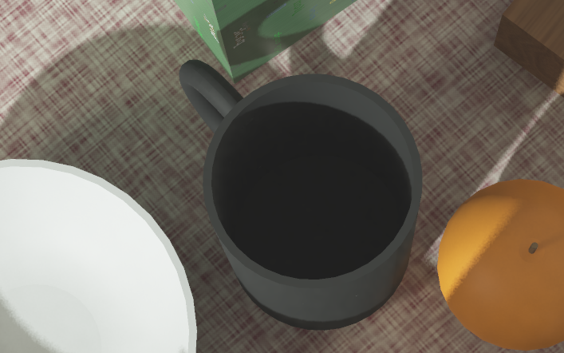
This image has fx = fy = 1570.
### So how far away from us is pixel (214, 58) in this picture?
0.67 m

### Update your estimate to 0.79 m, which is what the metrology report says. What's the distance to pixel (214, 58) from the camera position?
0.79 m

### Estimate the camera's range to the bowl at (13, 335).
0.759 m

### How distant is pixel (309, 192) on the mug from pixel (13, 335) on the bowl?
0.159 m

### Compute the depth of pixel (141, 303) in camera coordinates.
0.751 m

